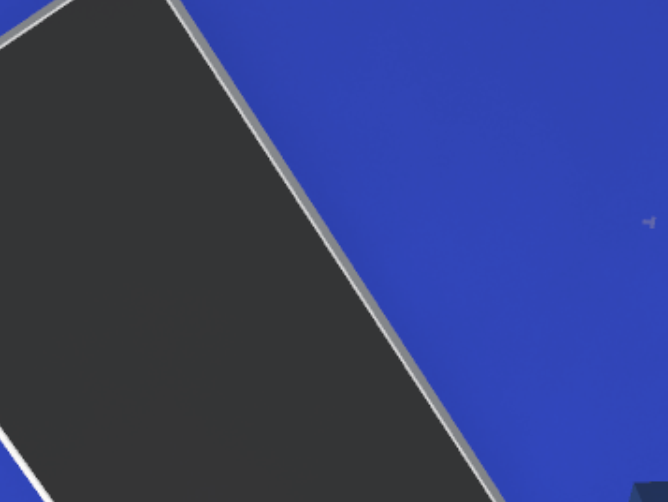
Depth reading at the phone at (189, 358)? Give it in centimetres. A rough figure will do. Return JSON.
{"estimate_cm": 20}
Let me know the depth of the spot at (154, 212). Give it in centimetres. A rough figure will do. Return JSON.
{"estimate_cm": 20}
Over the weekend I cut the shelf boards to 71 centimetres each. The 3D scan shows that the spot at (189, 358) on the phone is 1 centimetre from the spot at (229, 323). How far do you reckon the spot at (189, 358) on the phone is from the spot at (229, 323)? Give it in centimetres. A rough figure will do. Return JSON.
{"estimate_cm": 1}
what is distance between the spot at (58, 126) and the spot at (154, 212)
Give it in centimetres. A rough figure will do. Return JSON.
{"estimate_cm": 2}
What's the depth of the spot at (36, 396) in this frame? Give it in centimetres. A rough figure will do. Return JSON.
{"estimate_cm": 21}
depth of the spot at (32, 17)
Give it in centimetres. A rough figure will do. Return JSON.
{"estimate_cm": 20}
